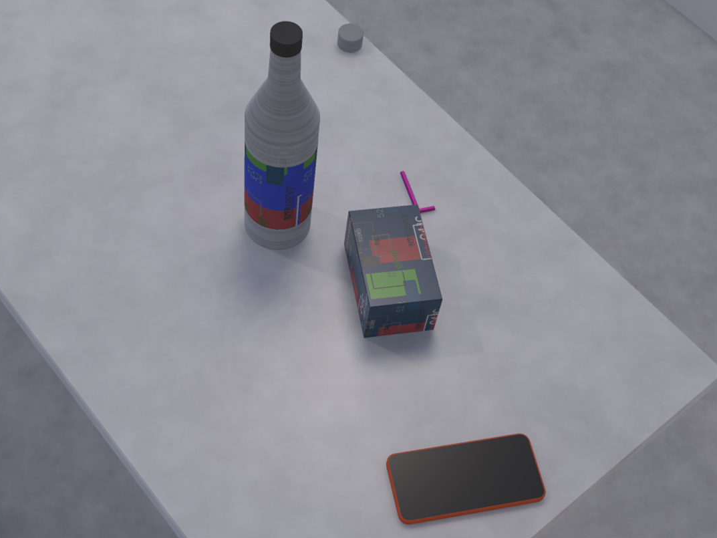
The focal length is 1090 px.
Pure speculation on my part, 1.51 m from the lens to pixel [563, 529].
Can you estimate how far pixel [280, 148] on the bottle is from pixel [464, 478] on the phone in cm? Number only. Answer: 37.7
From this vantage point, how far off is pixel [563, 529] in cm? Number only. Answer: 189.2
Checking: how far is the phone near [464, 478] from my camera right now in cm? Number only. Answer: 108.6
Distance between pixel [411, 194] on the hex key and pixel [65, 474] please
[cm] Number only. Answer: 92.6
